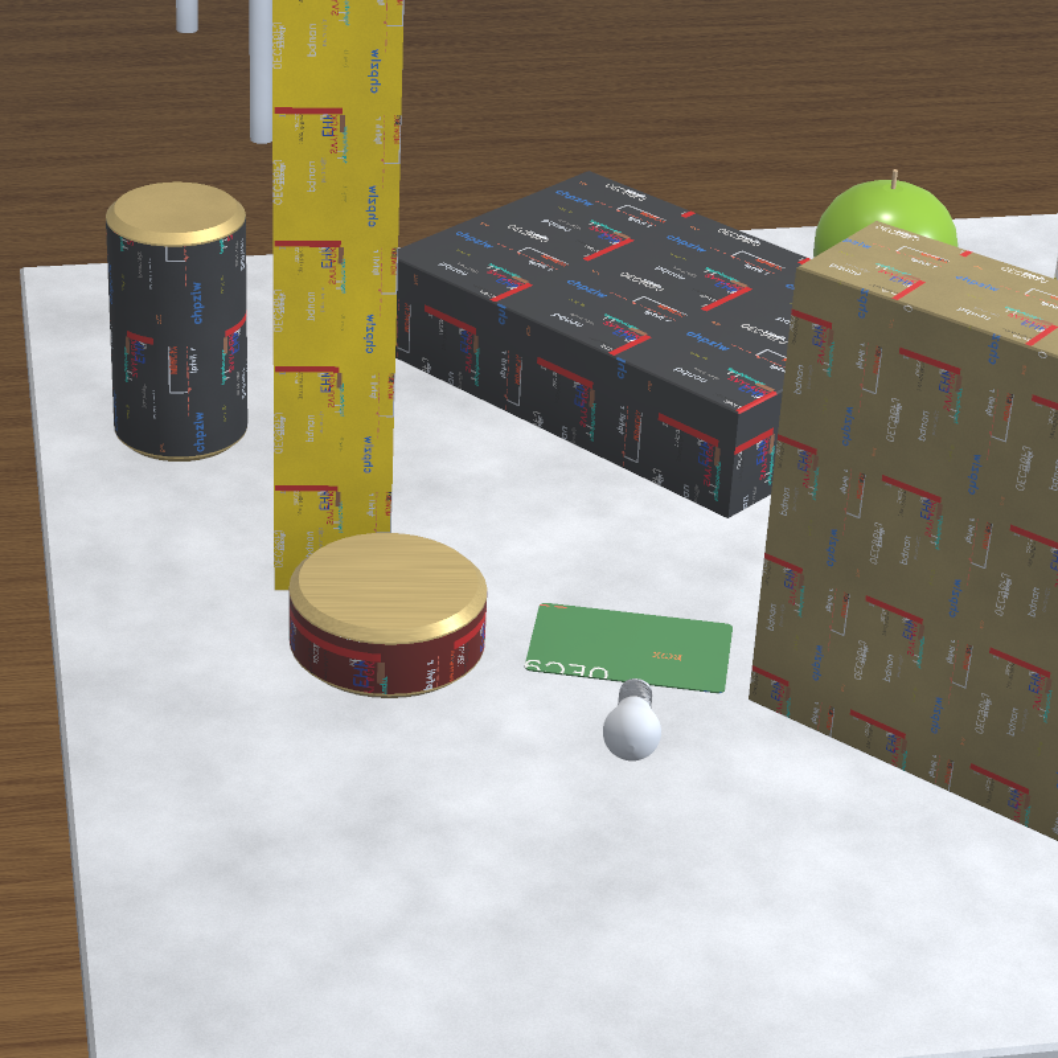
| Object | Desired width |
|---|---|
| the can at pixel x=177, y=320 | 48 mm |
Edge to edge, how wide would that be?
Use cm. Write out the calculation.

Distance from the camera ≈ 125.1 cm
Edges: (110, 323), (246, 320)
Size in the image = √((246 − 110)² + (323 − 320)²) = 136 px
Focal length ≈ 2630 px
Real size = distance from the camera × size in the image ÷ focal length = 125.1 × 136 ÷ 2630 = 6.5 cm
